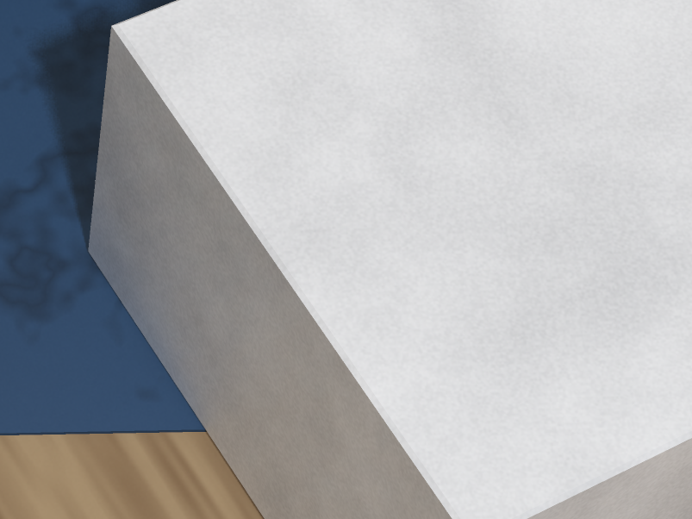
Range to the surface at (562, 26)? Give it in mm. 544 millimeters
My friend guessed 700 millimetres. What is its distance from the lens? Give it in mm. 544 millimeters
